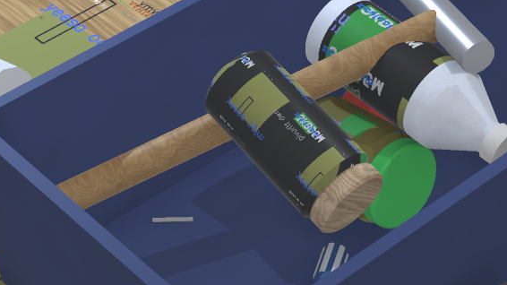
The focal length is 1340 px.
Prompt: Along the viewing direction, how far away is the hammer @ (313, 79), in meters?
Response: 1.002 m

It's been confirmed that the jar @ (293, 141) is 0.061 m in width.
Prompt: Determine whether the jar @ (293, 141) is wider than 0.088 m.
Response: no

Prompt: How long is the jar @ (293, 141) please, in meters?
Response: 0.142 m

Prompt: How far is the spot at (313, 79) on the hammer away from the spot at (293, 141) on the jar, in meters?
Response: 0.102 m

